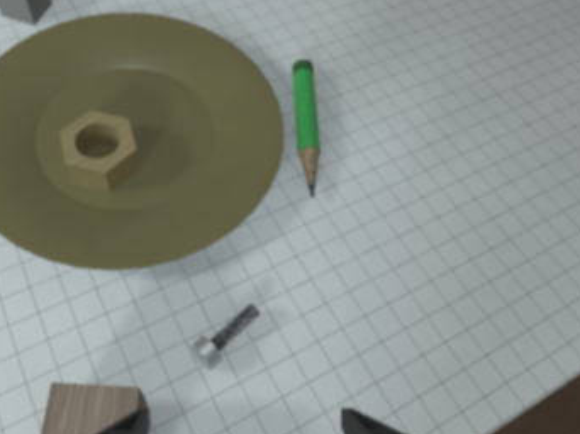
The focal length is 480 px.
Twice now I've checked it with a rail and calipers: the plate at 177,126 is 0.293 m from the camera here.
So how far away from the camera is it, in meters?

0.293

